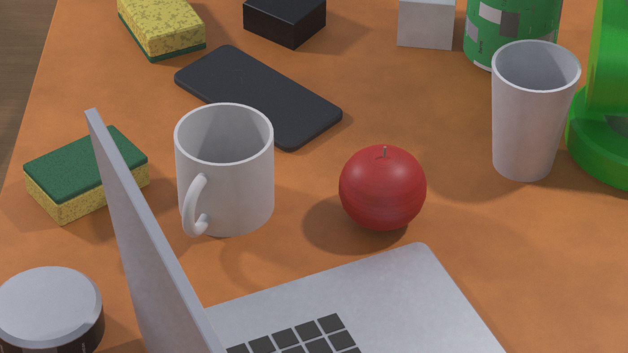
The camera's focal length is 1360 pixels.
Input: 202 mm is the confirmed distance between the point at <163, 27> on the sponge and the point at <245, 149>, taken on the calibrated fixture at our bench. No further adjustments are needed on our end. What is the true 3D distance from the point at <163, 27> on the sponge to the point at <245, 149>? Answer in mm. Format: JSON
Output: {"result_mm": 202}
